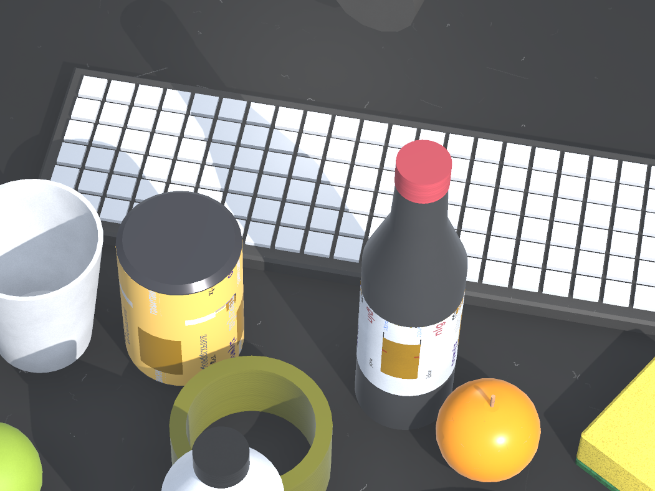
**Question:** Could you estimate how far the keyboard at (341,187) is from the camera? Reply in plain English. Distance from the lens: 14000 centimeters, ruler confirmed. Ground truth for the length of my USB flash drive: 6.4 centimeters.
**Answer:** It looks closer to 145.3 centimeters, so I'd double-check that 14000 centimeters.

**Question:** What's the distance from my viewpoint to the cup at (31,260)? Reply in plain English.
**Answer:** It's 139.7 centimeters away.

